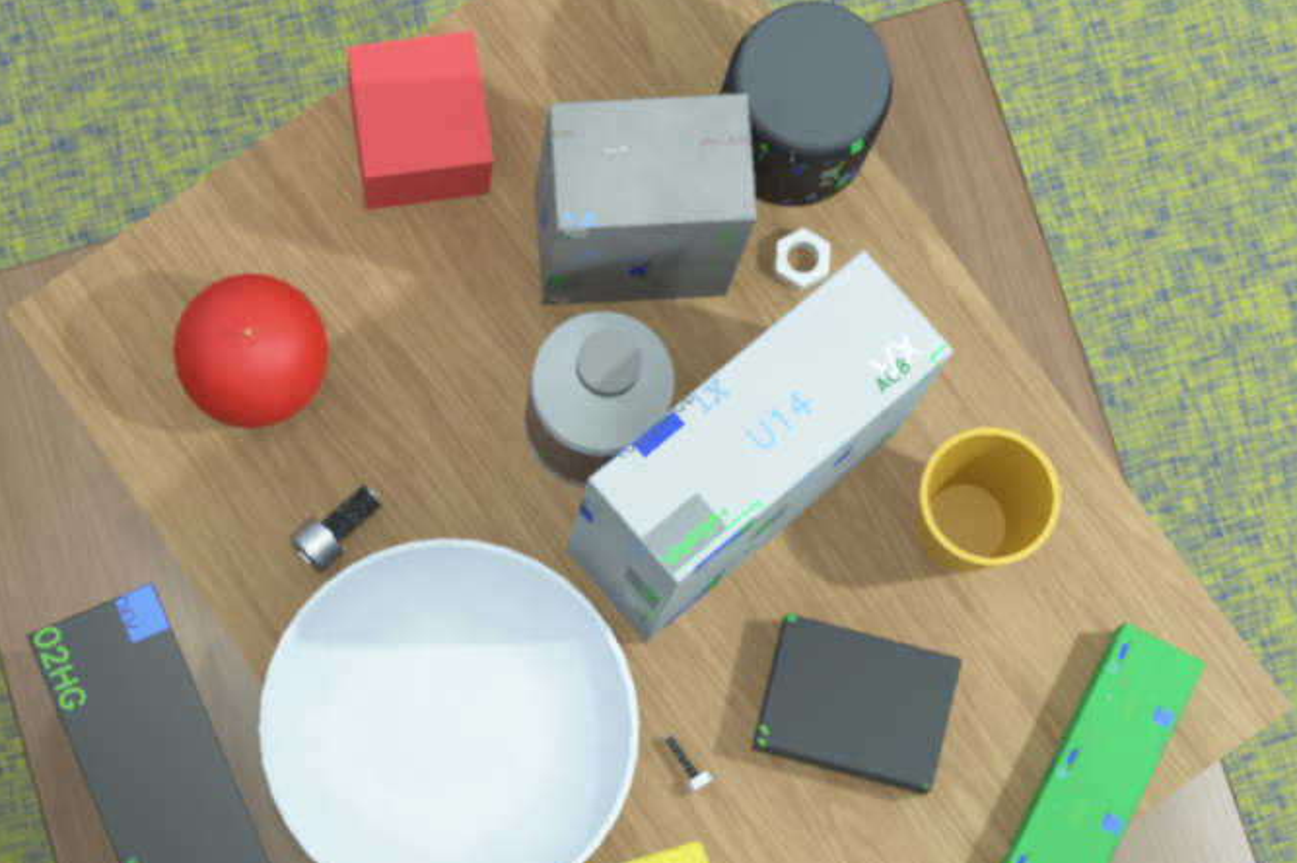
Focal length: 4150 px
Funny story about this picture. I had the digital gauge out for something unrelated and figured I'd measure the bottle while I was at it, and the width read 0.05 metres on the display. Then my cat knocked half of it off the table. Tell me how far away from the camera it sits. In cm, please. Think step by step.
Actual size = 5.0 cm (your figure)
Endpoints: (545, 341), (633, 440)
Size in the image = sqrt((633 - 545)**2 + (440 - 341)**2) = 132 px
Depth = focal length * actual size / size in the image = 4150 * 5.0 / 132 = 157.2 cm
